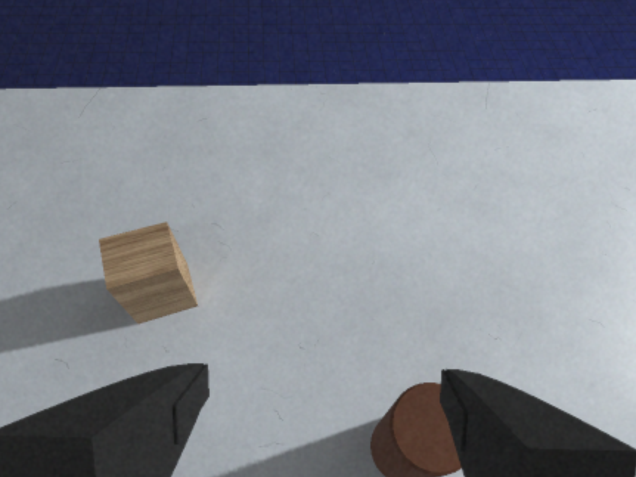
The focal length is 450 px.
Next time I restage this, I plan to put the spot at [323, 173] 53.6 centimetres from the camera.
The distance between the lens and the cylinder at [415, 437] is 20.9 centimetres.
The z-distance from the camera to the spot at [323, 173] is 40.2 centimetres.
